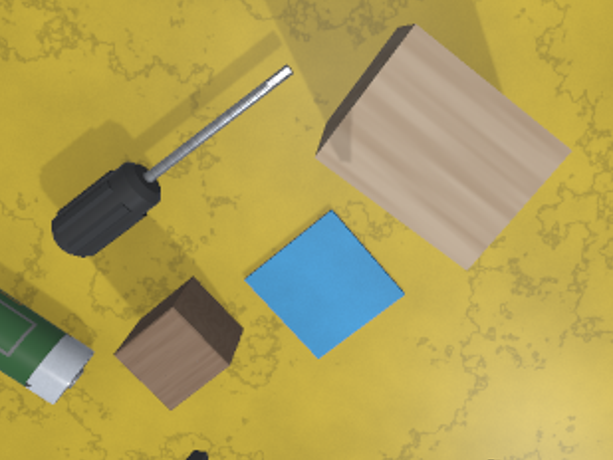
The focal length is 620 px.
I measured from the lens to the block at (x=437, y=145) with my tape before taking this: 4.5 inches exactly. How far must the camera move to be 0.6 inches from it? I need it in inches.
3.9 inches
